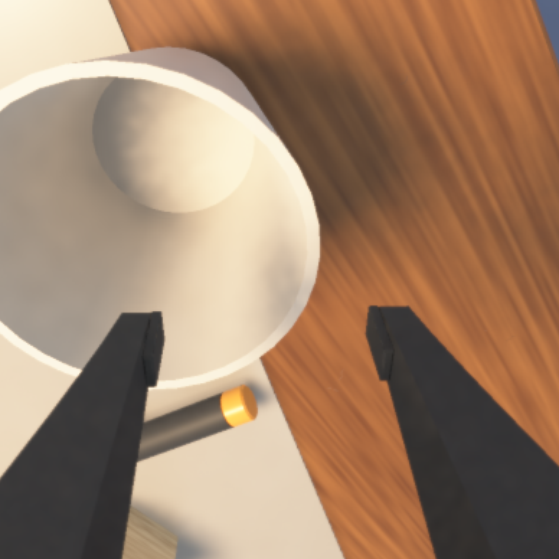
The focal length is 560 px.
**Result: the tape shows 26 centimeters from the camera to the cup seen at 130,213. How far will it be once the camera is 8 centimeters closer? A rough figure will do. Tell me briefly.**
It works out to 18 centimeters.

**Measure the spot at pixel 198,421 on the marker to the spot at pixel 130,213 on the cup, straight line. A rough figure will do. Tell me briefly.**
14 centimeters

